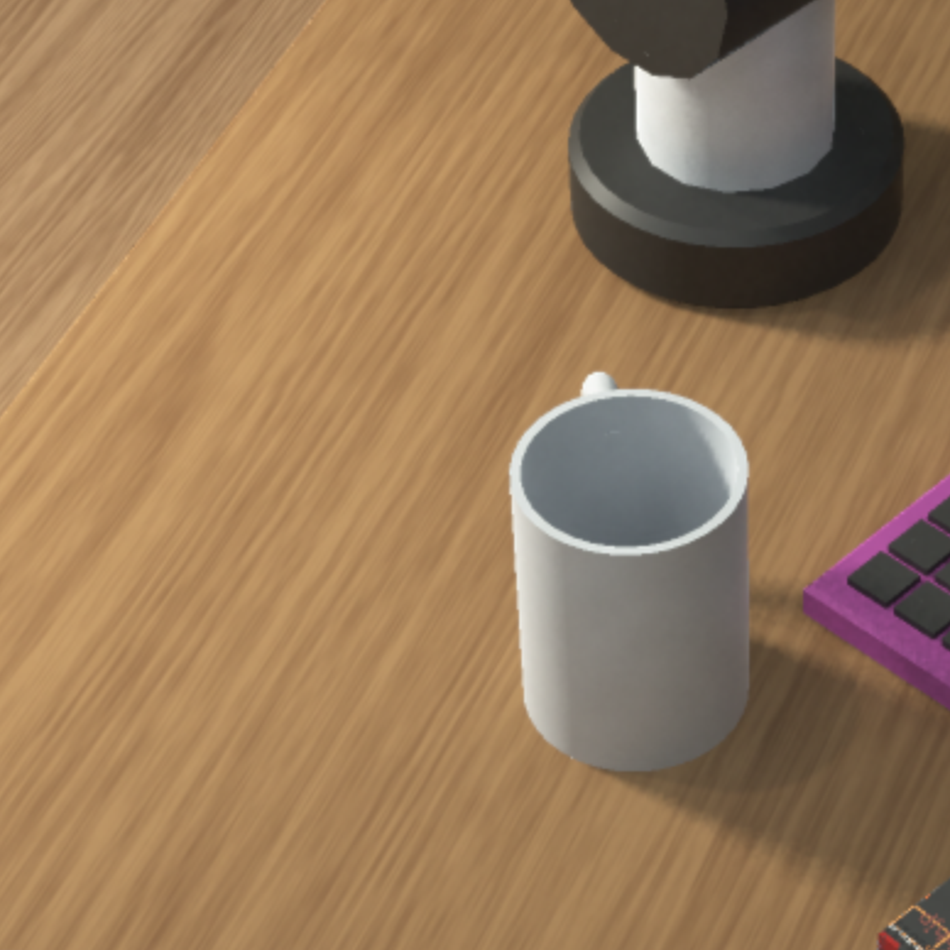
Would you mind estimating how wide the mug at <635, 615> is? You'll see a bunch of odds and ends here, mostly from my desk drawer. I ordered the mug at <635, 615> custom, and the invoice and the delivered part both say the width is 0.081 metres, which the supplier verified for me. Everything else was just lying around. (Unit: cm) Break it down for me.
Physical size = 8.1 cm, as given
There's nothing to calculate: the width is 8.1 cm.
